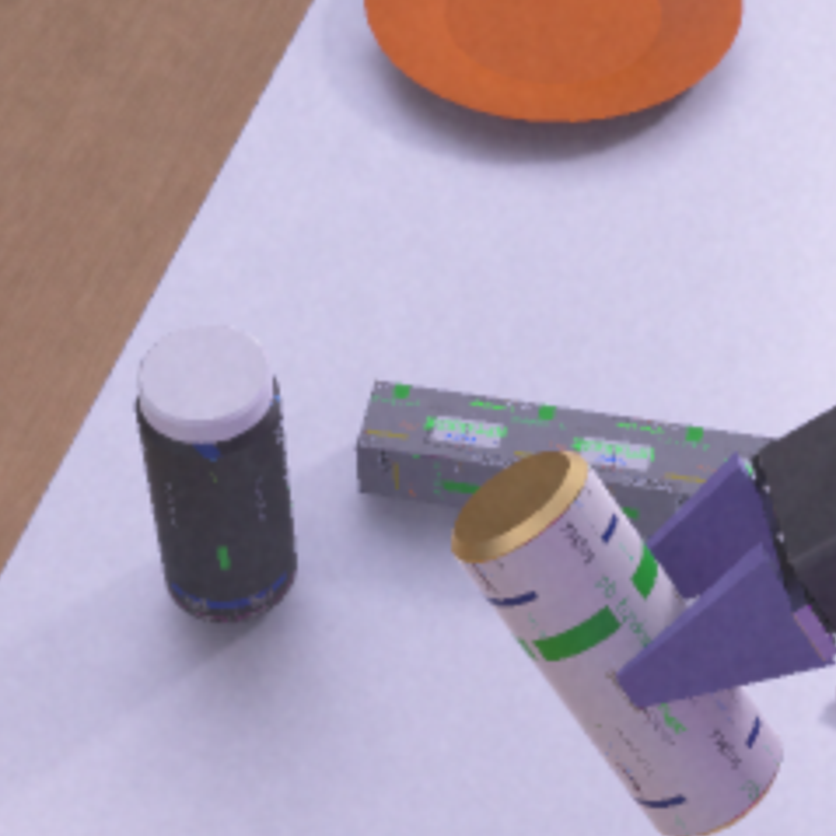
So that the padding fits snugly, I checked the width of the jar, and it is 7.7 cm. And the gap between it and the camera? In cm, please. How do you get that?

Real size = 7.7 cm, as given
Opposite edges: (147, 480), (286, 467)
Size in pixels = √((286 - 147)² + (480 - 467)²) = 140 px
Focal length ≈ 2160 px
Depth = focal length · real size / size in pixels = 2160 · 7.7 / 140 = 118.8 cm
